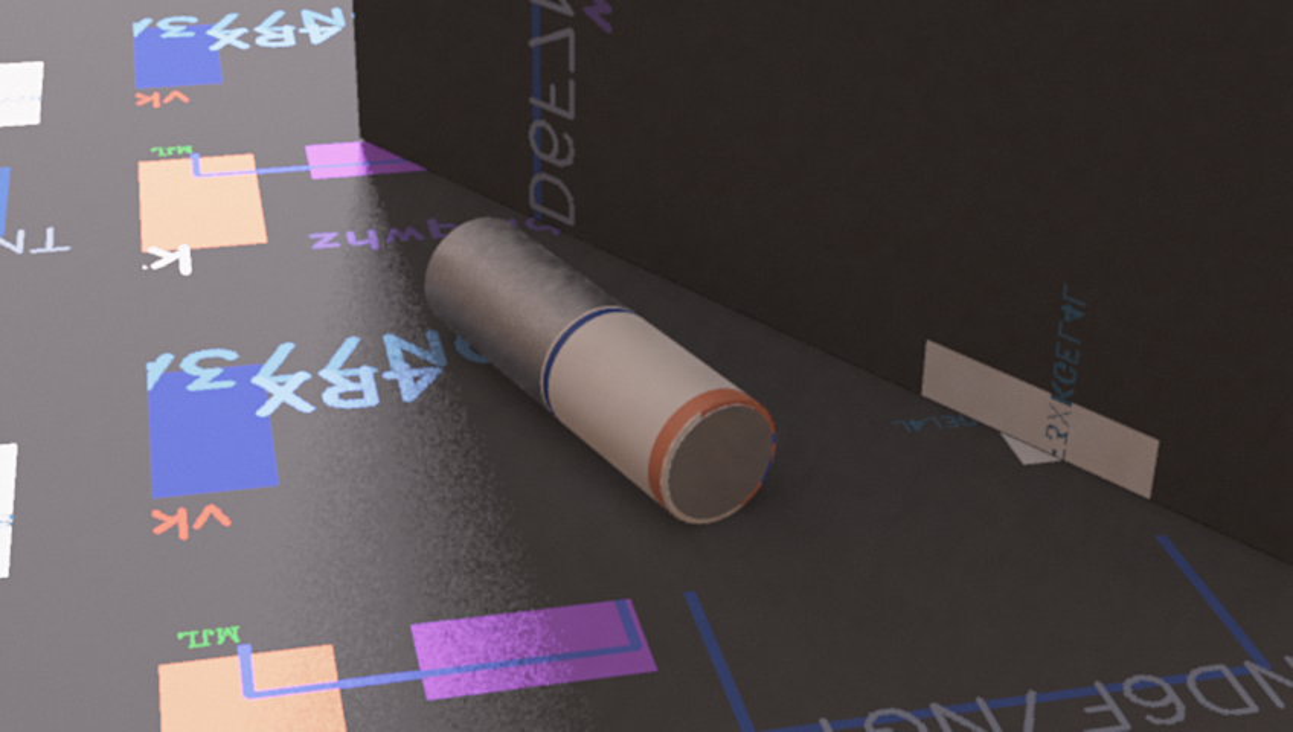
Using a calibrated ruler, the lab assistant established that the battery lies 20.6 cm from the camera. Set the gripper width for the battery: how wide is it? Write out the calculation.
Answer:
Depth ~ 20.6 cm, as given
Opposite edges: (557, 416), (639, 318)
Apparent span = sqrt((639 - 557)**2 + (416 - 318)**2) = 128 px
Focal length ~ 2070 px
Actual span = depth * apparent span / focal length = 20.6 * 128 / 2070 = 1.3 cm
